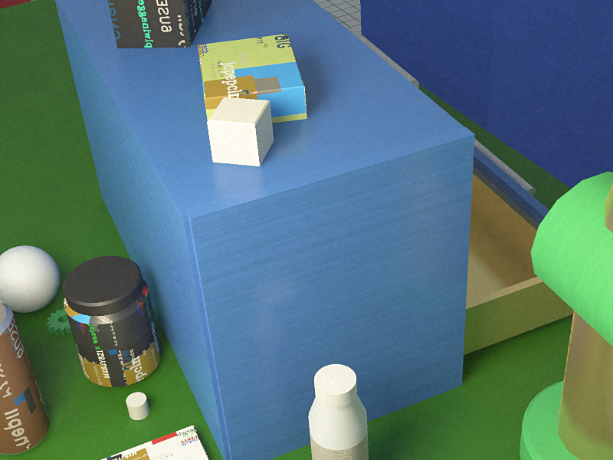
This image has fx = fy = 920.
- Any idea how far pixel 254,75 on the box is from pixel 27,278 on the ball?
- Roughly 13.4 inches
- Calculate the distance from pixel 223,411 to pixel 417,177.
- Roughly 9.2 inches
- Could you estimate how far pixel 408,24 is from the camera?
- Roughly 86.2 inches
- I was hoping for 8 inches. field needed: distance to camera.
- Roughly 86.2 inches
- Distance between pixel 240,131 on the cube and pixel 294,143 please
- Roughly 2 inches
